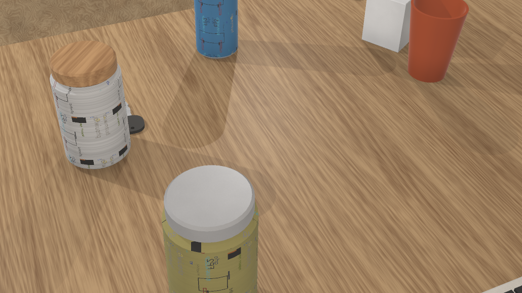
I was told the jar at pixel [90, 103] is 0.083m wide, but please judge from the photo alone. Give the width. 0.062m.
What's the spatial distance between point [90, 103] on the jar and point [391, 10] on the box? 0.398m.
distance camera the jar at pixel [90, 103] 0.587m.
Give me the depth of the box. 0.809m.
